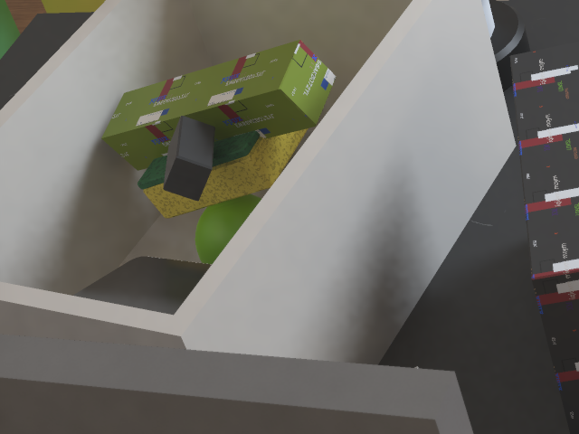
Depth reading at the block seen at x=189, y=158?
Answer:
Approx. 1041 millimetres
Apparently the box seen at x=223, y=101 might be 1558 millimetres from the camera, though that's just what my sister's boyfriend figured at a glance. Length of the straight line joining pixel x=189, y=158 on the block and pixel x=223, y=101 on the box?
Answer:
Approx. 56 millimetres
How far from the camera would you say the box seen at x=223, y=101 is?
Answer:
Approx. 1075 millimetres
